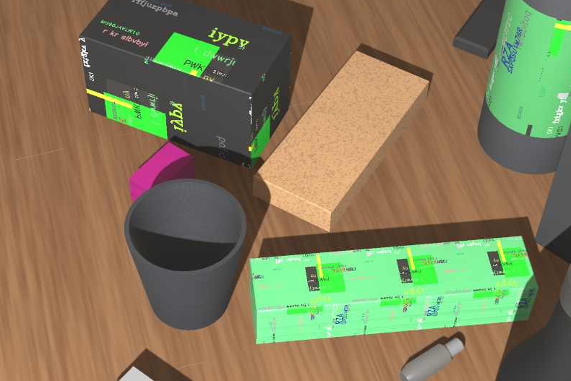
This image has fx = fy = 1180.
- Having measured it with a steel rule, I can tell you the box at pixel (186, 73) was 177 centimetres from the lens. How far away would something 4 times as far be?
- That would be 708 centimetres.
